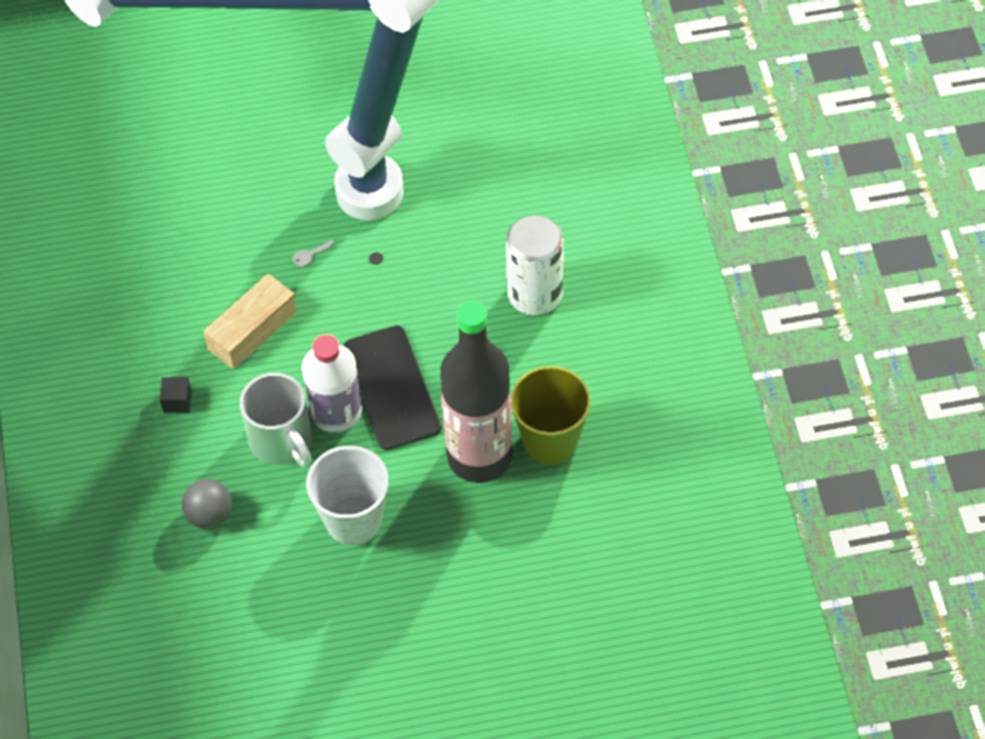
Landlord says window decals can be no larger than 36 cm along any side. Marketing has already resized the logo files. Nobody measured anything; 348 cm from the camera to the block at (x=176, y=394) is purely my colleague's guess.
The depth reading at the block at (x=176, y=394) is 264 cm.
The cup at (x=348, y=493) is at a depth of 259 cm.
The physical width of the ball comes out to 5 cm.
